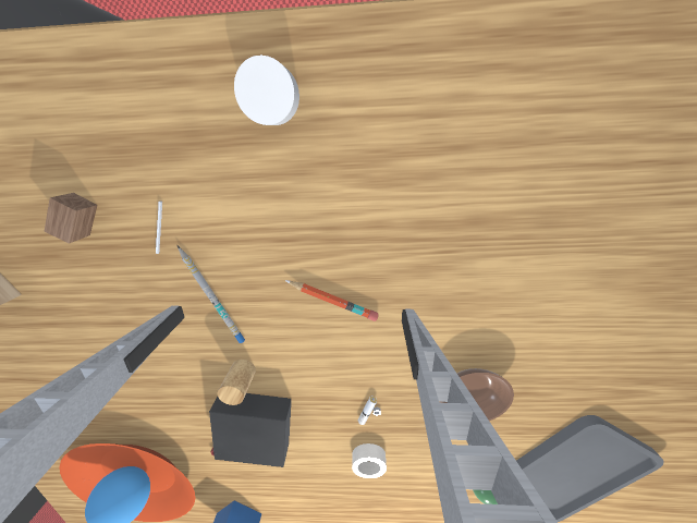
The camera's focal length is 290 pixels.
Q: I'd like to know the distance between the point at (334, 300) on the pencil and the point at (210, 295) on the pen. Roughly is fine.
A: 0.13 m
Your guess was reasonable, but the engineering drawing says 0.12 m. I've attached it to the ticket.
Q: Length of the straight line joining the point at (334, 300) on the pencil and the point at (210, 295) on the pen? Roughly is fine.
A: 0.12 m
